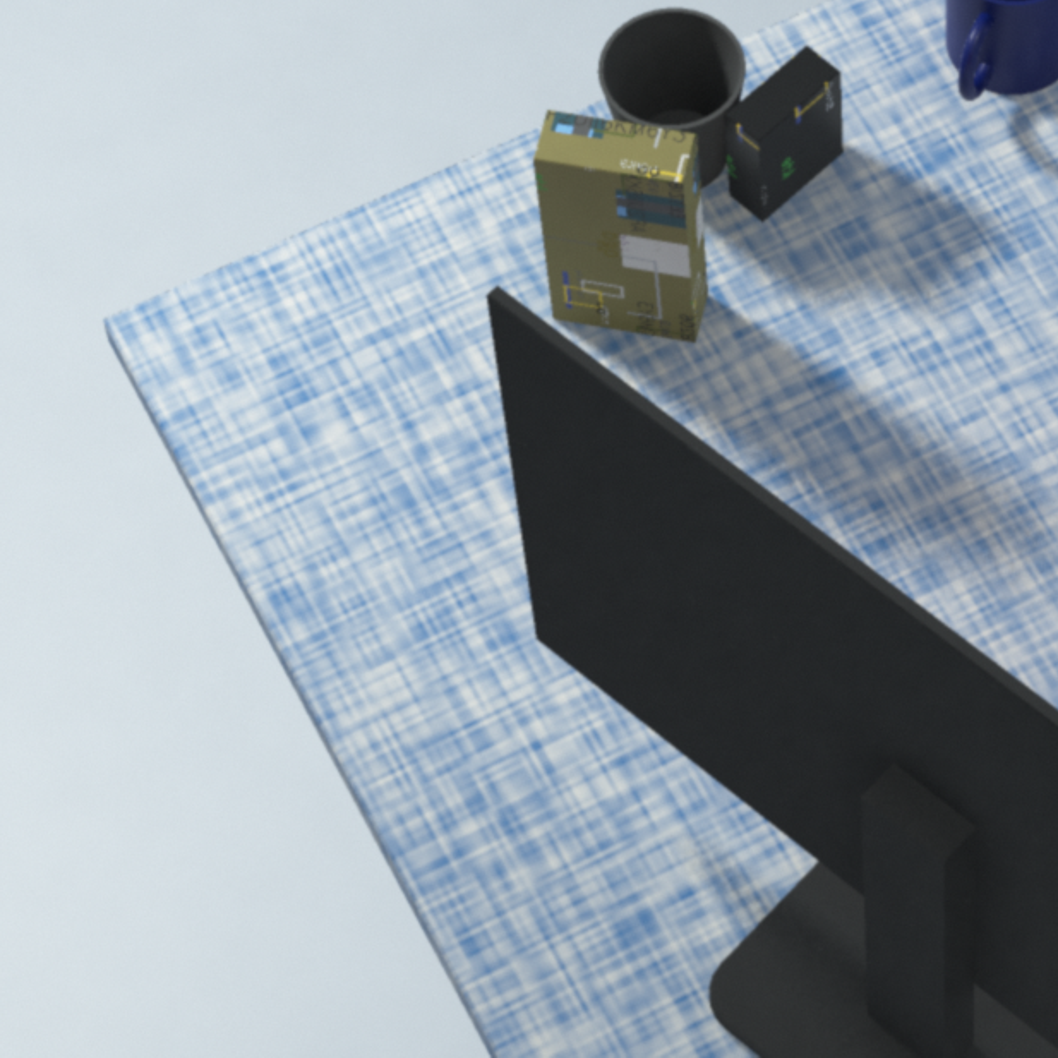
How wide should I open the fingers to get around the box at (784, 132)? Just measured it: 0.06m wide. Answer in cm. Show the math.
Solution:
True size ≈ 6.0 cm (as stated)
So the width is 6.0 cm.
